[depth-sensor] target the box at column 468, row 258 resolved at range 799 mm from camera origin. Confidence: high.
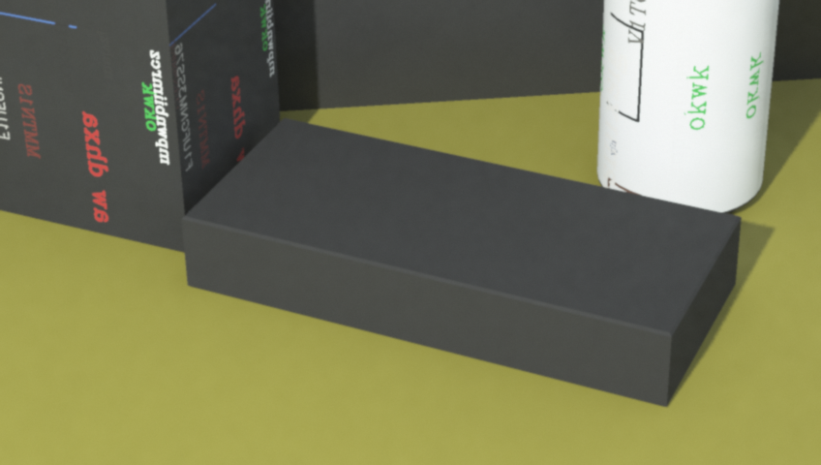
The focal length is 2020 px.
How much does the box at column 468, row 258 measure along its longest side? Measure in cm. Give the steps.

Distance ≈ 79.9 cm (as stated)
Opposite edges: (198, 202), (717, 314)
Apparent size = √((717 − 198)² + (314 − 202)²) = 531 px
Real size = distance × apparent size ÷ focal length = 79.9 × 531 ÷ 2020 = 21.0 cm
